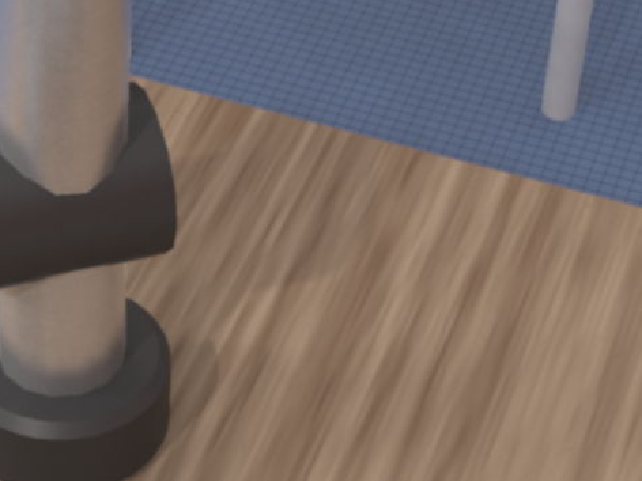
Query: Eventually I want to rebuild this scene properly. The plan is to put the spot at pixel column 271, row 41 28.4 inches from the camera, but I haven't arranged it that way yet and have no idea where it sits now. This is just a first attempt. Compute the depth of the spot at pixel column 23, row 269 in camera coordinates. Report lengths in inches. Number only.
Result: 28.4
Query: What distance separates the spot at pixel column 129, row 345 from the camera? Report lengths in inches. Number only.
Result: 31.2
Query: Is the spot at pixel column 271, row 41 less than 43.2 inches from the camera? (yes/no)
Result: No.
